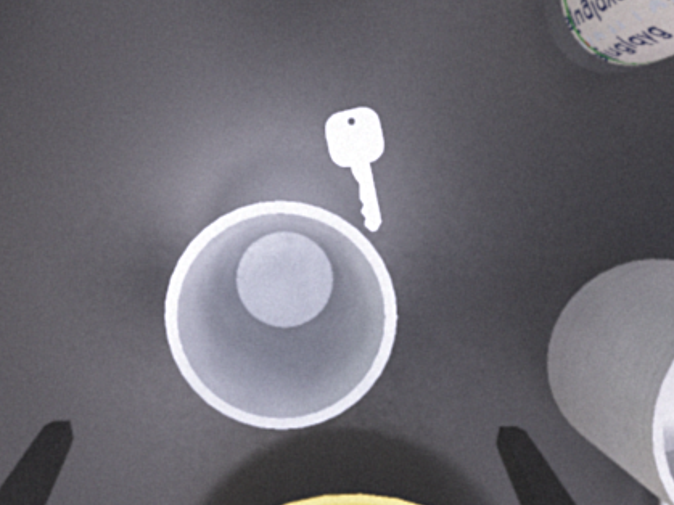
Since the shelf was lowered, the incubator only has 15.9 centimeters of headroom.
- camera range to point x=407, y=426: 26.3 centimeters
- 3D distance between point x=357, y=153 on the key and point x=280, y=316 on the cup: 7.6 centimeters
